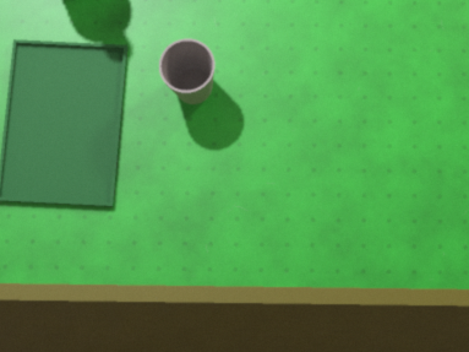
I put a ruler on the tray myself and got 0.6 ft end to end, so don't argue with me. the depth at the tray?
6.2 ft
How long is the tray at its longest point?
0.6 ft
